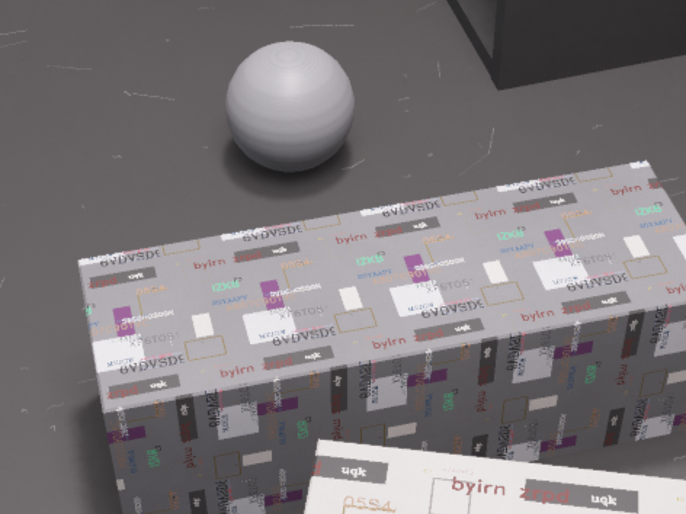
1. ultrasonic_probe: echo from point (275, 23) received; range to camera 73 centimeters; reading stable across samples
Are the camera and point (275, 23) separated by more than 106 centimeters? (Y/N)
N.
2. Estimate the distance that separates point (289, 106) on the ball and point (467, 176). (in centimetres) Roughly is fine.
Roughly 9 centimeters.
